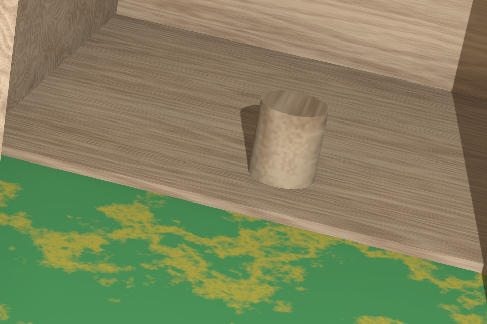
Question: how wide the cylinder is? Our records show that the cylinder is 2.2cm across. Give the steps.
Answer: True span = 2.2 cm (given)
Answer: 2.2 cm
